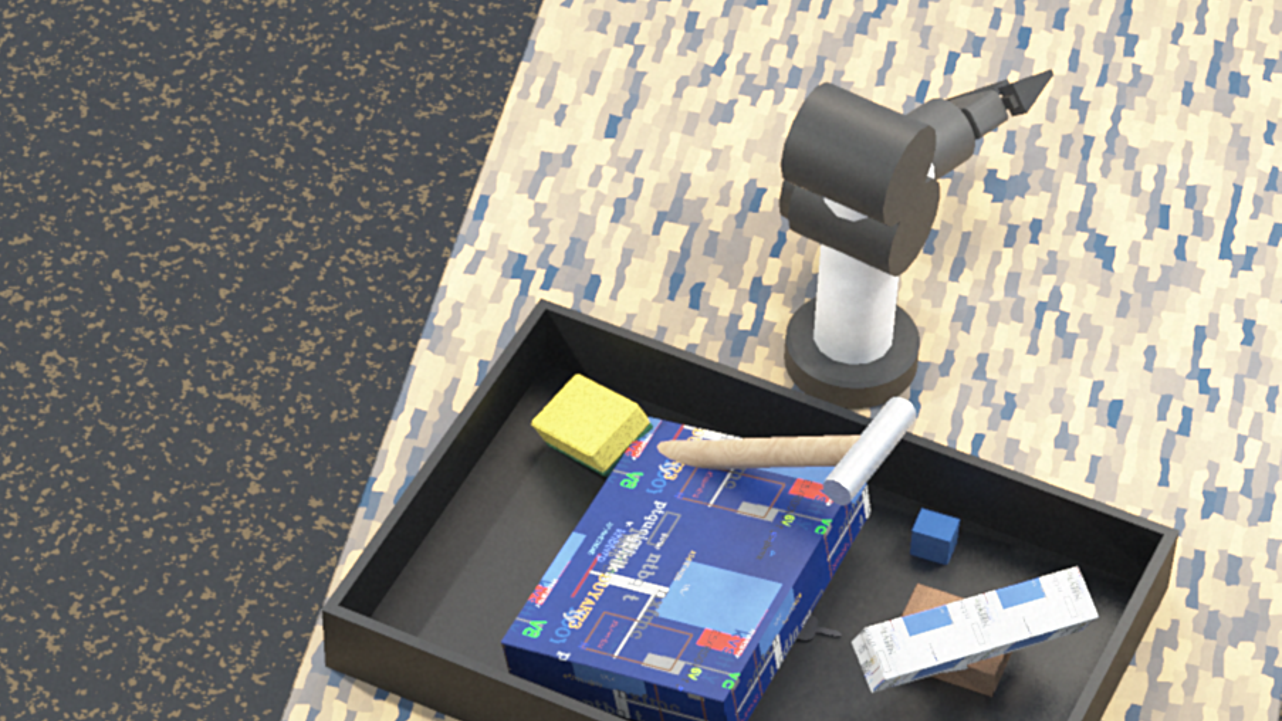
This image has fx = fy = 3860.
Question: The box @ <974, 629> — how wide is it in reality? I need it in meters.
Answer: 0.05

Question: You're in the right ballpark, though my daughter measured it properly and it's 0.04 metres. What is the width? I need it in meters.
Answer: 0.04

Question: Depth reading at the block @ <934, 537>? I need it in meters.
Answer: 2.63

